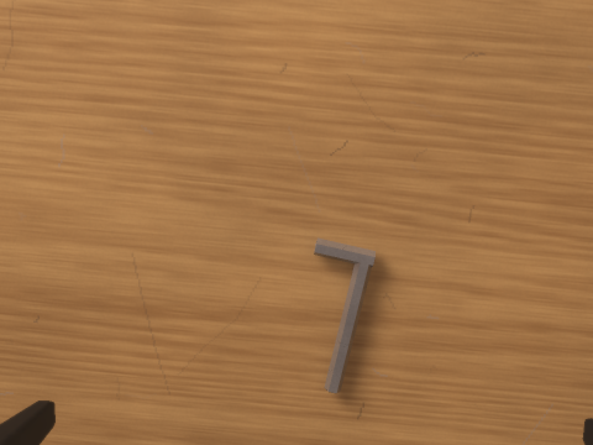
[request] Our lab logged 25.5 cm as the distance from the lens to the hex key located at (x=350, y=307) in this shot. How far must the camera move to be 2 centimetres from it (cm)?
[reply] Going by the figure you gave, it's 23.5 centimetres.
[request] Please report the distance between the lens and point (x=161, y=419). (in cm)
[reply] The camera is 27.5 centimetres from point (x=161, y=419).
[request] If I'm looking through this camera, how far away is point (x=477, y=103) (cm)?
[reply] 24.4 centimetres.
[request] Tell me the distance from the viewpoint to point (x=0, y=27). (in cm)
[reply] 24.9 centimetres.
